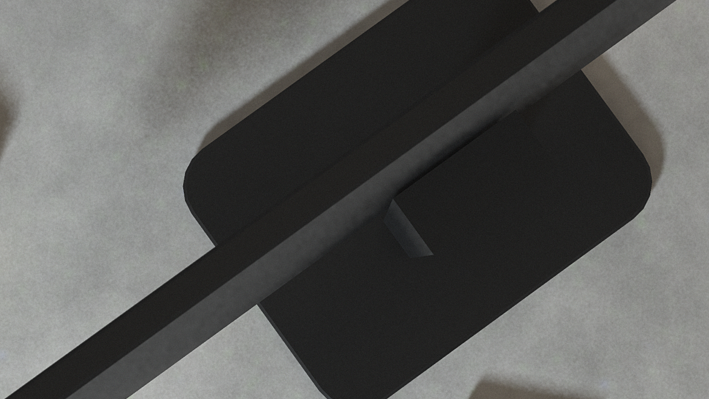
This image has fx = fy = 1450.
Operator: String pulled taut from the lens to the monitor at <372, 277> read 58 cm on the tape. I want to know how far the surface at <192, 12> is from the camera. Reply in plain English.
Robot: The depth of the surface at <192, 12> is 59.3 cm.
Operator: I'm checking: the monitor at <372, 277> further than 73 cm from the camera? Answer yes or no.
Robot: No
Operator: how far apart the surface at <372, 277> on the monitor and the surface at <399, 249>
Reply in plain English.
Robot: Measured point to point, the surface at <372, 277> on the monitor and the surface at <399, 249> are 1.5 cm apart.
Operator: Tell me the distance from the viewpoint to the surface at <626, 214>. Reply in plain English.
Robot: The range from the camera to the surface at <626, 214> is 58 cm.
